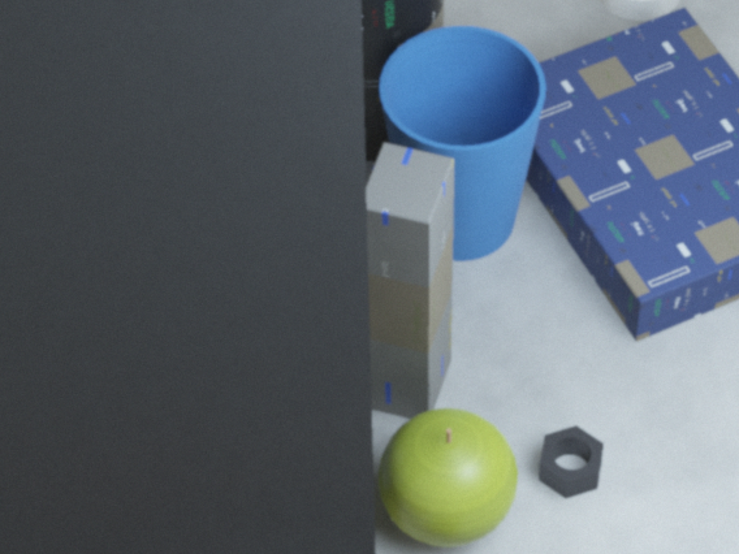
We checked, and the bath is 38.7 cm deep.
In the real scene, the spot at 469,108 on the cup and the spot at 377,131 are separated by 6.1 cm, point to point.
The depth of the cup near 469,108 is 150.8 cm.
